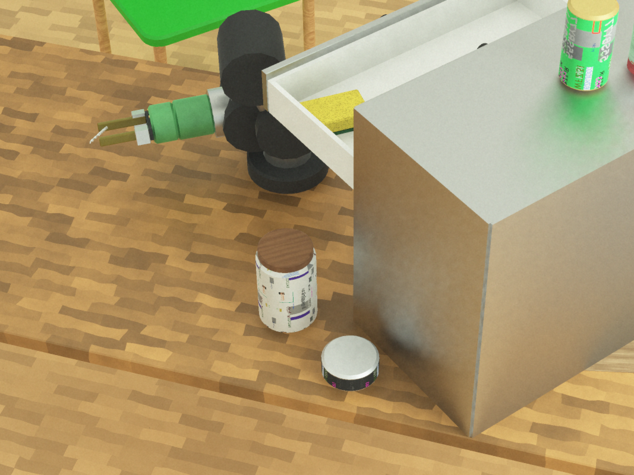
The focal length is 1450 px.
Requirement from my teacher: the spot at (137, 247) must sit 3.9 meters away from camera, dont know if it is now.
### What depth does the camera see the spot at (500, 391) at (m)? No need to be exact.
2 meters

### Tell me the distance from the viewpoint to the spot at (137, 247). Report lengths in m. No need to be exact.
2.3 meters

